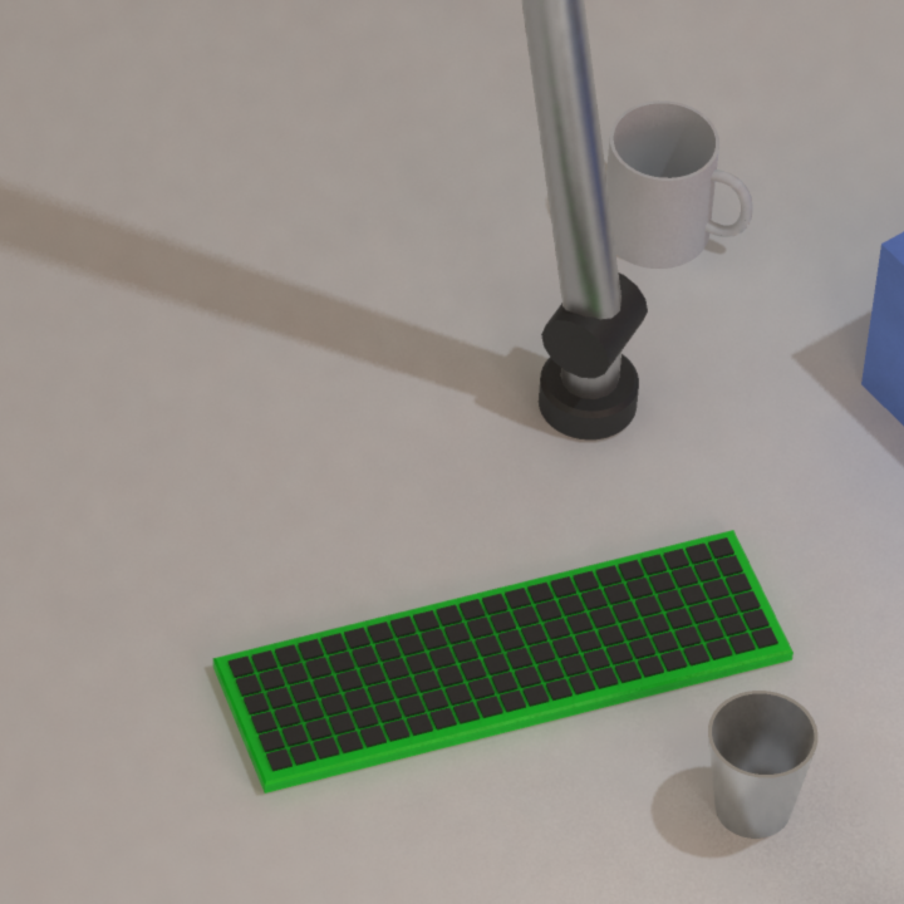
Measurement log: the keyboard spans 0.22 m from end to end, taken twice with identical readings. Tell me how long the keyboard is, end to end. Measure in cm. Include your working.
True size ~ 22.0 cm (from the question)
No estimate is needed, so the answer is 22.0 cm.
